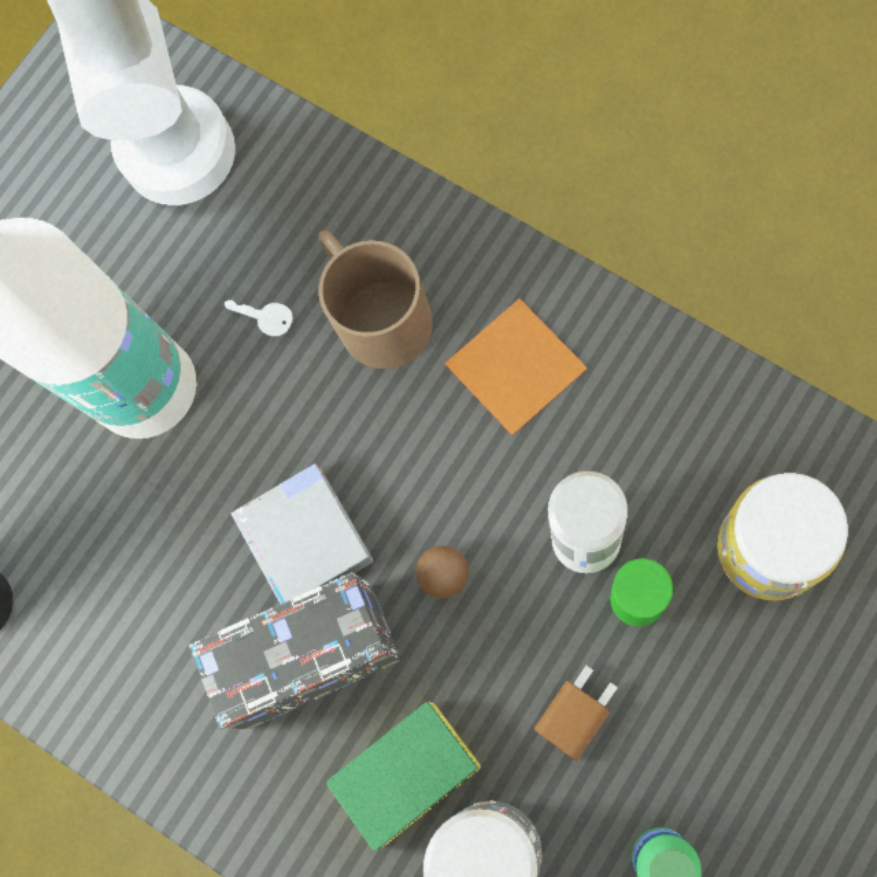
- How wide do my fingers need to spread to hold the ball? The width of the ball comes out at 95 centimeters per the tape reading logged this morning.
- 95 centimeters can't be right. It looks like about 3.8 centimeters.
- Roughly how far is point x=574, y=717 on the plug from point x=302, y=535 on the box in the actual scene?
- 24.8 centimeters
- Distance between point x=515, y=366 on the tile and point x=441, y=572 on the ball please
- 18.3 centimeters
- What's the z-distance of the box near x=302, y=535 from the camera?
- 91.6 centimeters
